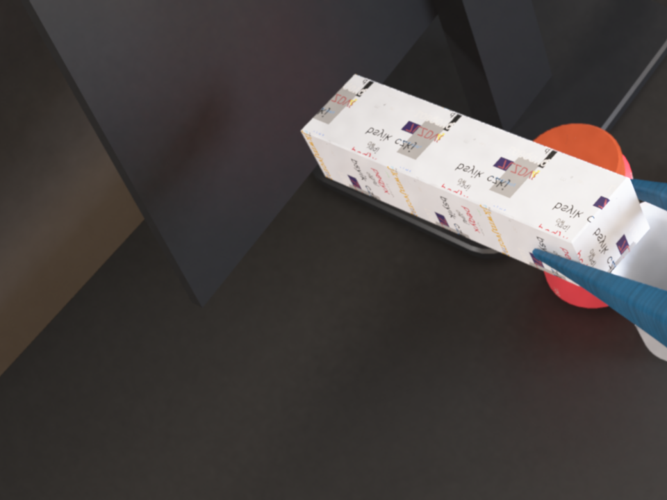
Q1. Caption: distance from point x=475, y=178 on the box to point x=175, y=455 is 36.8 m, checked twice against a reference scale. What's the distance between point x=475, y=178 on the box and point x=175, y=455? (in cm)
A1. 36.8 m can't be right. It looks like about 36.8 centimeters.

